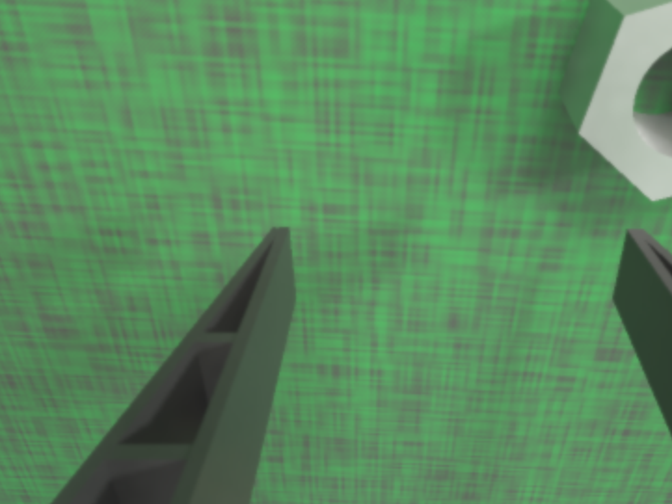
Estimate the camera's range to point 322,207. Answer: It's about 14.6cm away.
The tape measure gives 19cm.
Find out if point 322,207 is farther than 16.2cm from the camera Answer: yes
